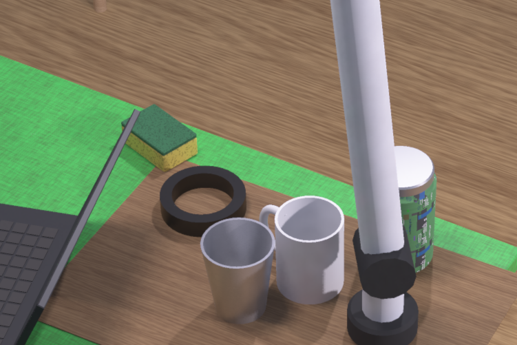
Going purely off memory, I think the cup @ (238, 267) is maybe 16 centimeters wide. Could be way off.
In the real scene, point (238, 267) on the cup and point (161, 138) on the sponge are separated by 33 centimeters, point to point.
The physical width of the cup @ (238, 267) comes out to 7 centimeters.
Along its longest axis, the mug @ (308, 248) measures 13 centimeters.
